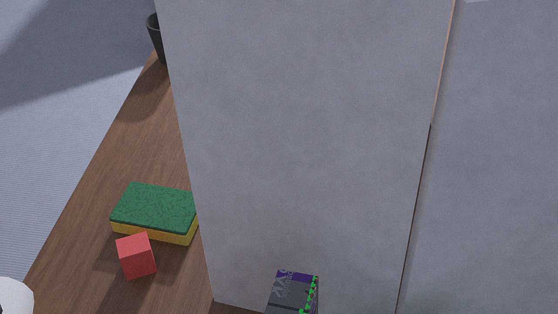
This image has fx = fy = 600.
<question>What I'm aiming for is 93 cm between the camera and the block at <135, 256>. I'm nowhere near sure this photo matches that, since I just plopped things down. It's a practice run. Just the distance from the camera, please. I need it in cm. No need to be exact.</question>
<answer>70</answer>
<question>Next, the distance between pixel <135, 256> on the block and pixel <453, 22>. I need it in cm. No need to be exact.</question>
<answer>47</answer>
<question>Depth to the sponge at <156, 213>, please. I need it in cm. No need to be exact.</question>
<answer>77</answer>
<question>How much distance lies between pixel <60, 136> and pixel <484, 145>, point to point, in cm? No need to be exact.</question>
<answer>188</answer>
